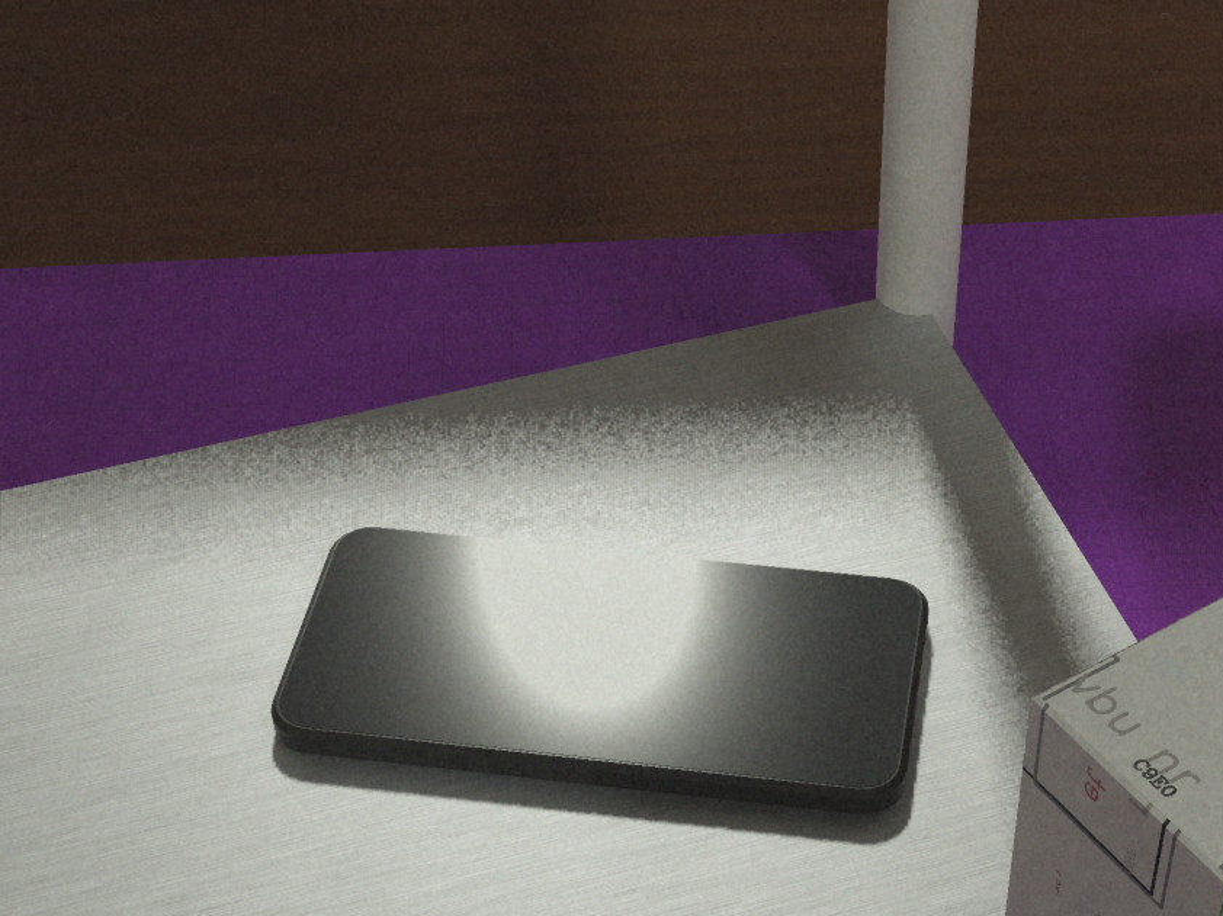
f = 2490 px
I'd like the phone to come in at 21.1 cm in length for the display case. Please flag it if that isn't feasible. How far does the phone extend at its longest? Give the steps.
Distance ≈ 55.7 cm
Edge pixels: (300, 632), (916, 700)
Size in pixels = sqrt((916 - 300)^2 + (700 - 632)^2) = 620 px
Actual size = distance * size in pixels / focal length = 55.7 * 620 / 2490 = 13.9 cm
